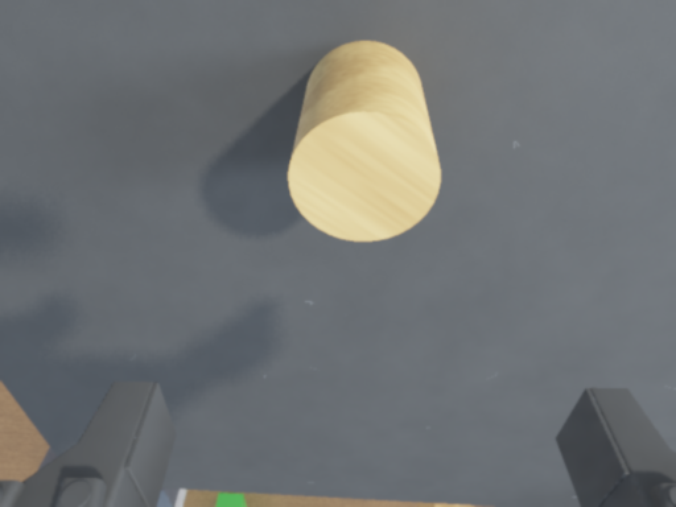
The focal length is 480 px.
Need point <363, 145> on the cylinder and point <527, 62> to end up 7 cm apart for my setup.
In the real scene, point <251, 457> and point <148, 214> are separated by 24 cm, point to point.
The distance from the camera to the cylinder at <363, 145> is 13 cm.
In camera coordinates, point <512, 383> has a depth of 31 cm.
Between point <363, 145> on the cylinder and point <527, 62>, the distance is 8 cm.
